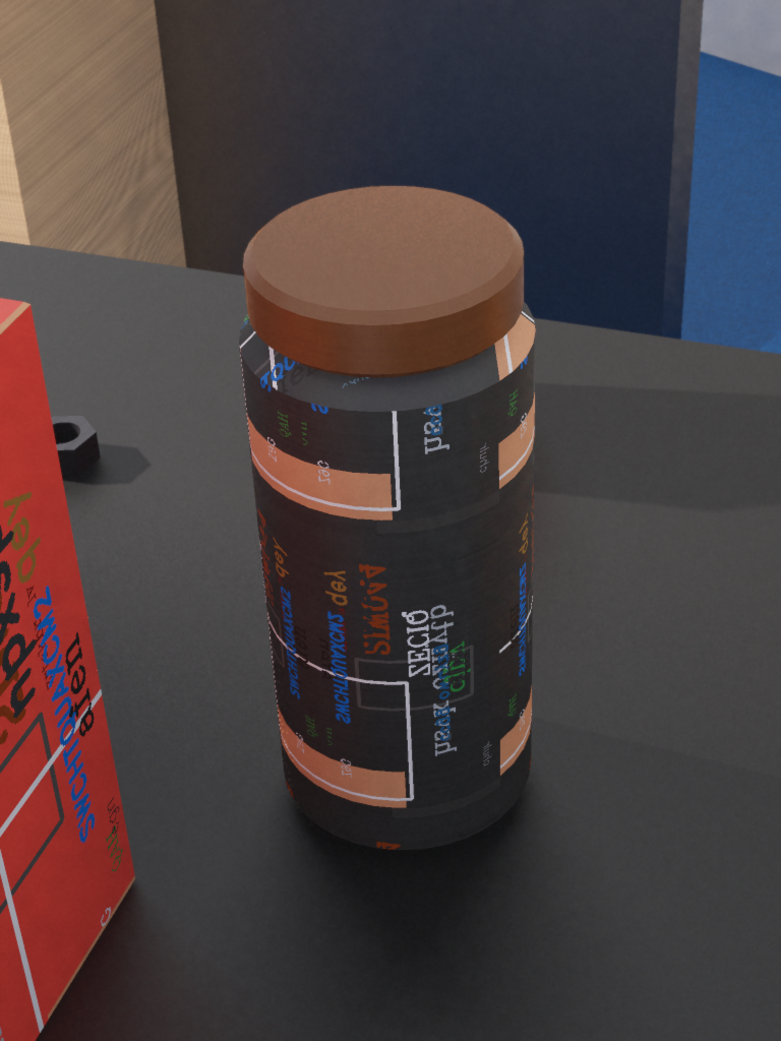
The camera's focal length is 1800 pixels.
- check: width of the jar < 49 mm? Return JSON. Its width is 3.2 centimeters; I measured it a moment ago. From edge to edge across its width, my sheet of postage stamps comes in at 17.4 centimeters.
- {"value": true}
